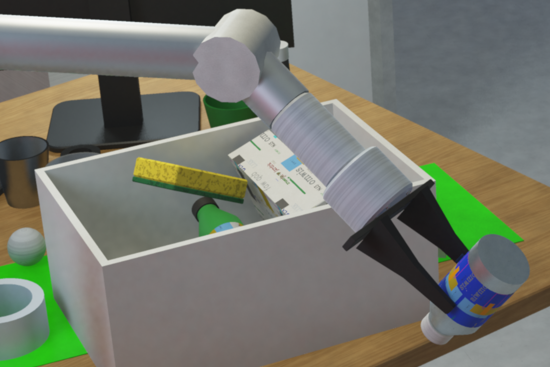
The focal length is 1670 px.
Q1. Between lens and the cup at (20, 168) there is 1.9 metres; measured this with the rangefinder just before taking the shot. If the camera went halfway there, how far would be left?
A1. 0.95 metres

